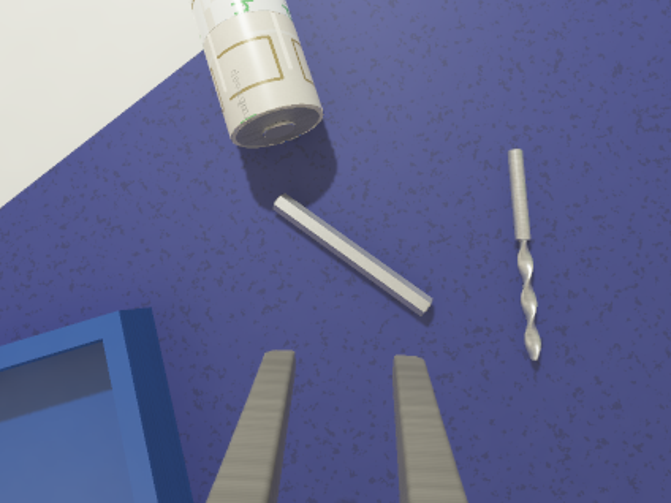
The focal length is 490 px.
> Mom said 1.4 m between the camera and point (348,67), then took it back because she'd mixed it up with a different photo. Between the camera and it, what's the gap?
0.182 m.
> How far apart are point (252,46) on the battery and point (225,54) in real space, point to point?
Approximately 0.01 m.
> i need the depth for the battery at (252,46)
Its depth is about 0.152 m.
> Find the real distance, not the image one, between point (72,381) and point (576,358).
Estimated: 0.176 m.
